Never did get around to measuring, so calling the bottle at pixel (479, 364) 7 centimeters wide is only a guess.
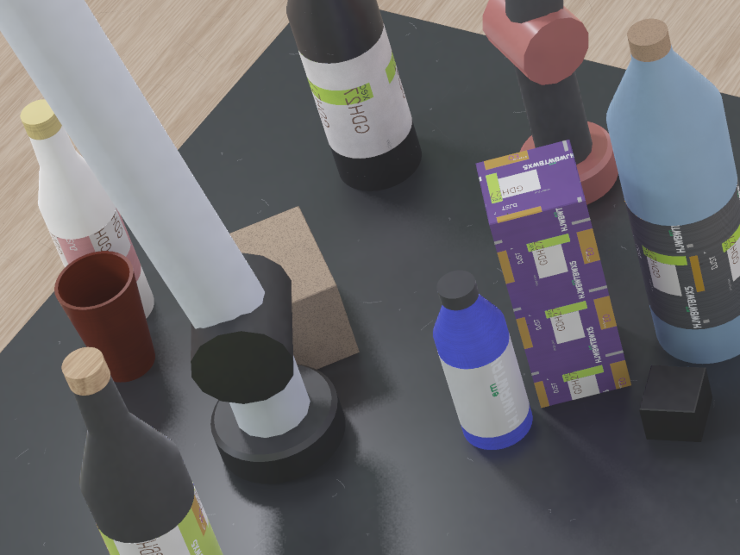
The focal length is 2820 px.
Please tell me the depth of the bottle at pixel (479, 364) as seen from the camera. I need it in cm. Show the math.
True size ≈ 5.6 cm
Edge pixels: (443, 370), (512, 349)
Size in the image = √((512 - 443)² + (370 - 349)²) = 72 px
Distance = focal length × true size / size in the image = 2820 × 5.6 / 72 = 219.3 cm
